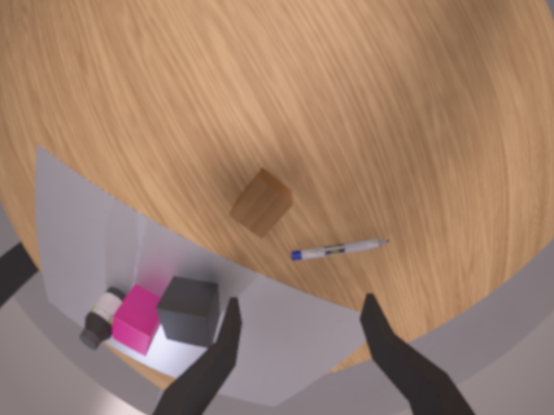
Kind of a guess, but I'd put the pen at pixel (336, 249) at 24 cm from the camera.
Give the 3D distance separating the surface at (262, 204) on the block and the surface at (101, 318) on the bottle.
27.4 cm
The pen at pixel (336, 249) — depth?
24.3 cm
